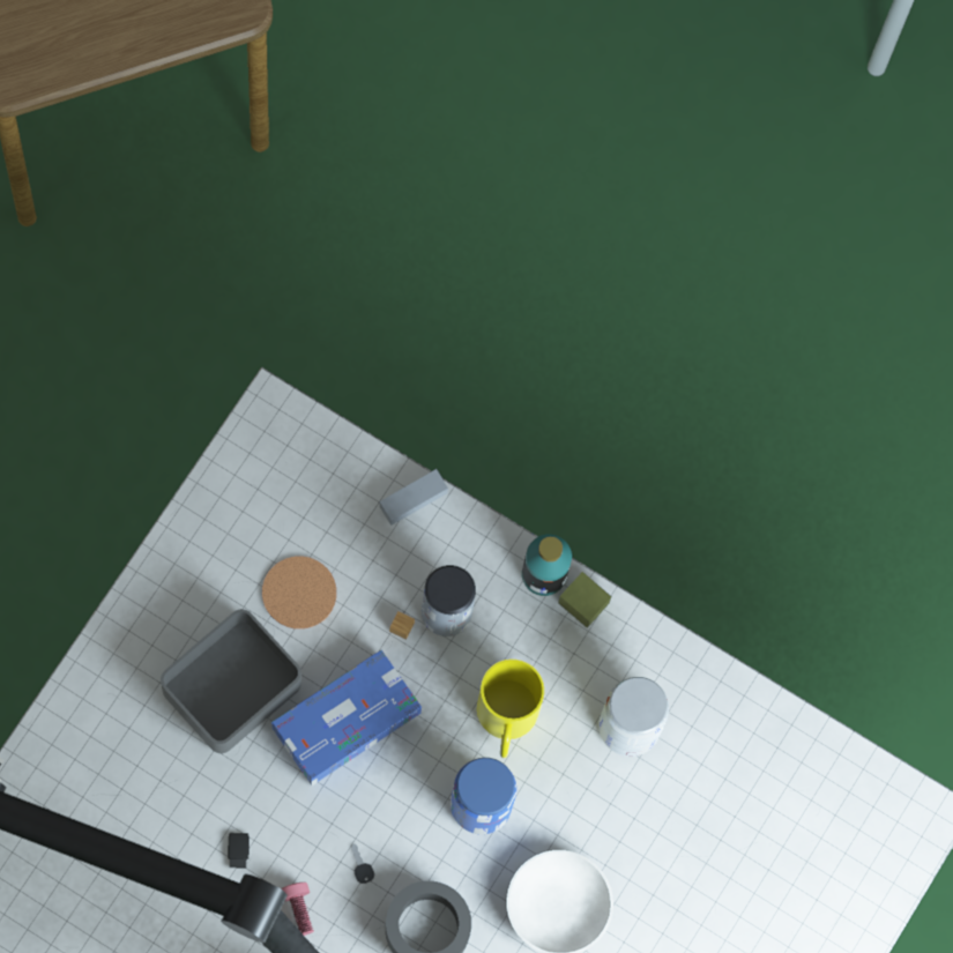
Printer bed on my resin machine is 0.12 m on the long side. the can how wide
Around 0.06 m across.
